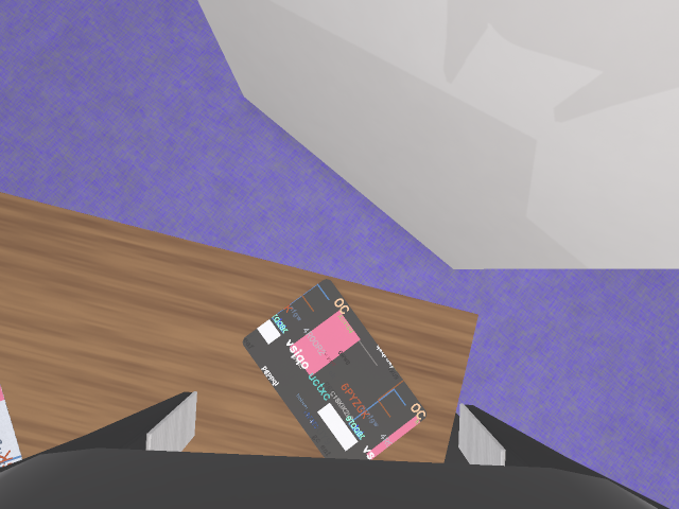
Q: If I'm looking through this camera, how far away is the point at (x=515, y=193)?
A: 43 cm
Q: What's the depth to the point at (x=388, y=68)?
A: 39.4 cm
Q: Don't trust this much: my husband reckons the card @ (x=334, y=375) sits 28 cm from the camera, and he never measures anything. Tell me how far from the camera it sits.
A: 17.7 cm
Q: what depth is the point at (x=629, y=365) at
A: 95.7 cm
